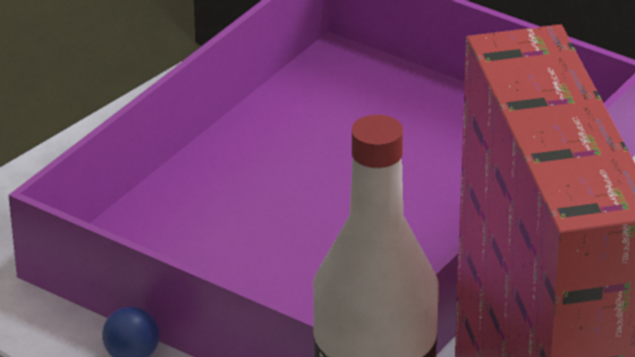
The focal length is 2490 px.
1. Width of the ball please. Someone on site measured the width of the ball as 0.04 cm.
It looks closer to 0.04 m, so I'd double-check that 0.04 cm.
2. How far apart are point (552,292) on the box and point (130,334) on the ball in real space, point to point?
approximately 0.4 m
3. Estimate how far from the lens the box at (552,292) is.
approximately 1.41 m
